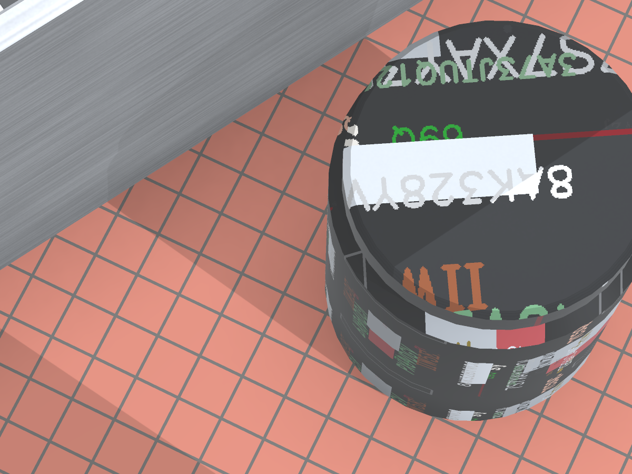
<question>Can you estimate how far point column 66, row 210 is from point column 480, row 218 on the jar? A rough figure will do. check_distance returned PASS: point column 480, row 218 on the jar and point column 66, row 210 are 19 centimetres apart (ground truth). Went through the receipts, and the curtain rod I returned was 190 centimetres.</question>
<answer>It comes to 19 centimetres.</answer>
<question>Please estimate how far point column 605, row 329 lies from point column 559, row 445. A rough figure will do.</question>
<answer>It comes to 5 centimetres.</answer>
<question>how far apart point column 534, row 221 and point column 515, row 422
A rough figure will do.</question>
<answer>16 centimetres</answer>
